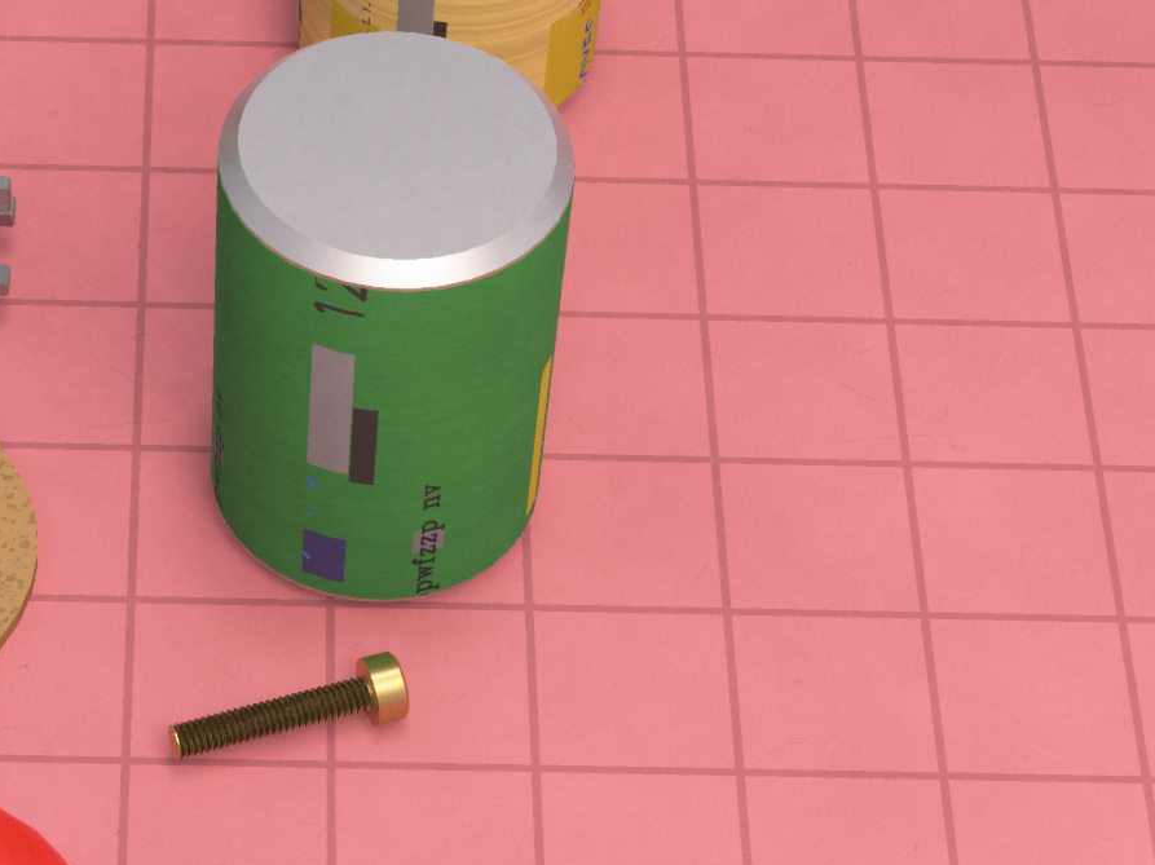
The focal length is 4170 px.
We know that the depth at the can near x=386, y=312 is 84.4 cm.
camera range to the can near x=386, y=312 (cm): 84.4
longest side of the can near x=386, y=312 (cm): 12.6
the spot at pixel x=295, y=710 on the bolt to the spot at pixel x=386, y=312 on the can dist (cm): 9.7
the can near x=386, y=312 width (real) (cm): 7.2
